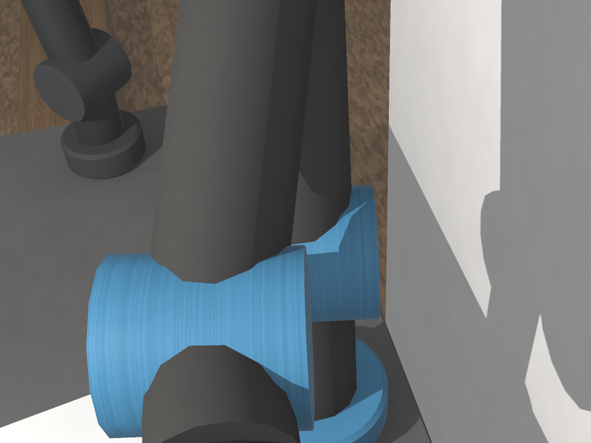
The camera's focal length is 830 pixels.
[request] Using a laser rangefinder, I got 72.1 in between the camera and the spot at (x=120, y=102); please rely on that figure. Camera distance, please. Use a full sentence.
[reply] The camera sees the spot at (x=120, y=102) at a depth of 72.1 in.
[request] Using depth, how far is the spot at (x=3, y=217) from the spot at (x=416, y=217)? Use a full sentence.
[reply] As the crow flies, the spot at (x=3, y=217) to the spot at (x=416, y=217) is 18.4 in.
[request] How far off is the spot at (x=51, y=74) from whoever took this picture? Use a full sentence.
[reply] Relative to the camera, the spot at (x=51, y=74) sits at a depth of 30.1 in.
